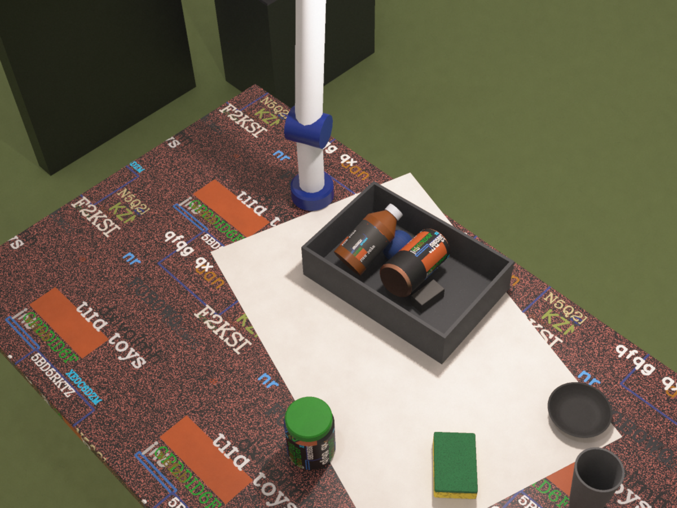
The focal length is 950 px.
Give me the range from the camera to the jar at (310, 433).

4.5 ft

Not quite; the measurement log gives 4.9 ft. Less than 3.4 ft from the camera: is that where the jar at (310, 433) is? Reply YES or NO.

NO

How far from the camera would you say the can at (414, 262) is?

5.7 ft

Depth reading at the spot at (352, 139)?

11.1 ft

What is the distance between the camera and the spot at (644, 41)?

12.1 ft

